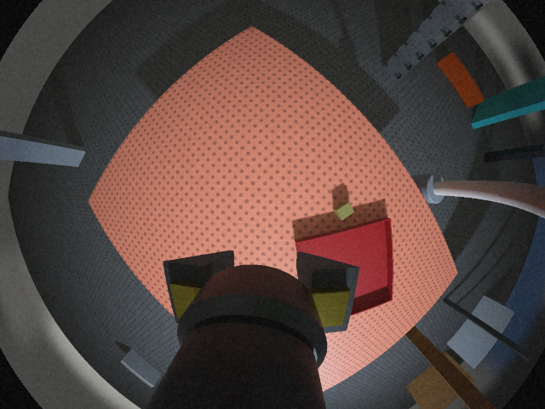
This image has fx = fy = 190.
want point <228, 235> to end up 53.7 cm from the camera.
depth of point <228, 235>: 43.8 cm
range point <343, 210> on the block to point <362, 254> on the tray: 13.5 cm
